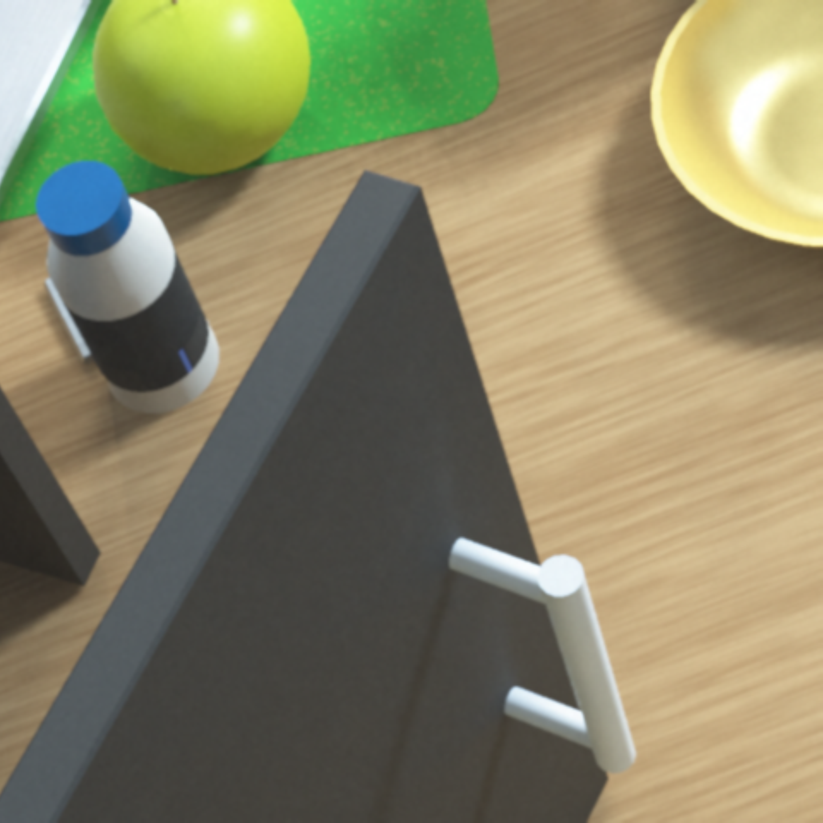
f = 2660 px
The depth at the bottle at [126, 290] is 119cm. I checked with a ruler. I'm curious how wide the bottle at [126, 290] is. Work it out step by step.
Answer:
Distance from the camera = 119.0 cm (your figure)
Opposite edges: (69, 313), (178, 259)
Span in the image = √((178 − 69)² + (313 − 259)²) = 122 px
Real span = distance from the camera × span in the image ÷ focal length = 119.0 × 122 ÷ 2660 = 5.5 cm
